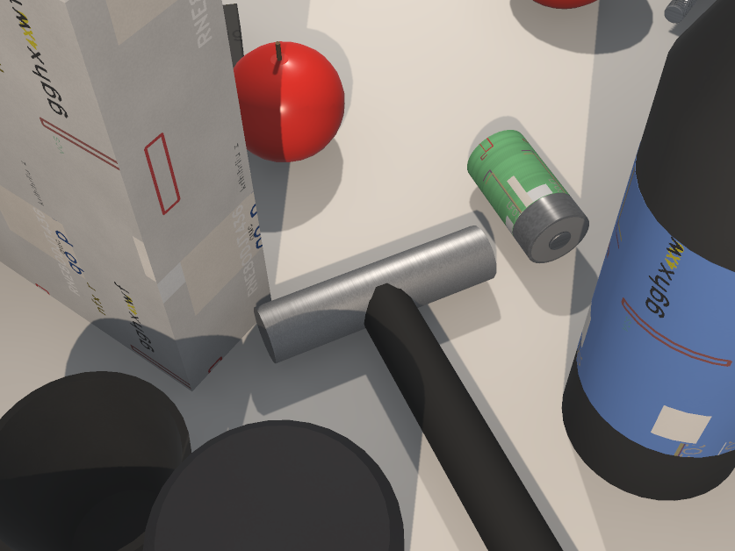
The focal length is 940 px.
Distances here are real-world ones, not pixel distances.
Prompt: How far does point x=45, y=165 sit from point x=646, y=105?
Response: 331 mm

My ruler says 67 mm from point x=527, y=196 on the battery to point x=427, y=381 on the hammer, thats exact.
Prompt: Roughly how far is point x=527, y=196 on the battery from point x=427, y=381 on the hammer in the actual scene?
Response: 67 mm

